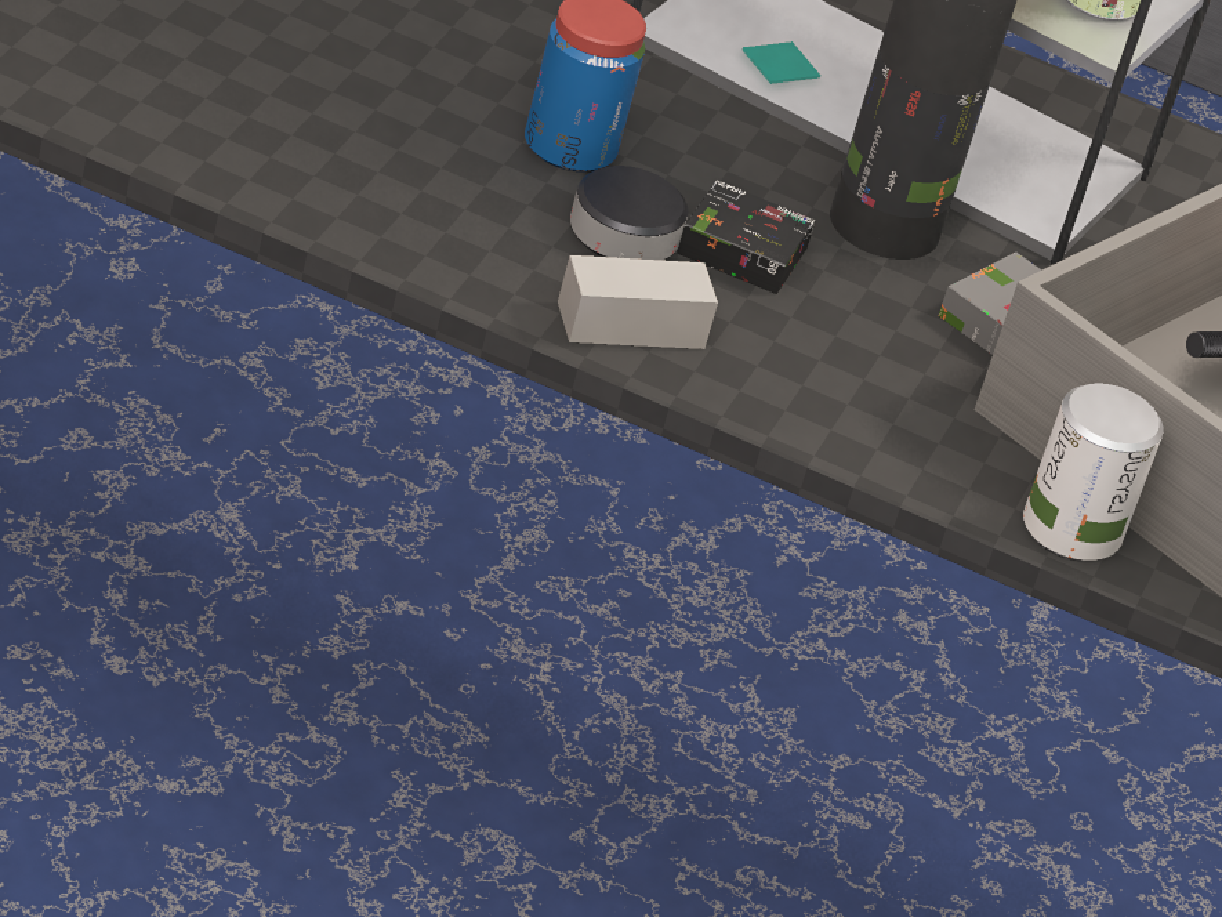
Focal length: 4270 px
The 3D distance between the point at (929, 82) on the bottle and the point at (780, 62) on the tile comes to 0.28 meters.
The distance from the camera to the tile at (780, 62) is 3.43 meters.
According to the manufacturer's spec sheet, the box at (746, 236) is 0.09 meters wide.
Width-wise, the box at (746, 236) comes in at 0.09 meters.
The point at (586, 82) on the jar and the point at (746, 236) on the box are 0.17 meters apart.
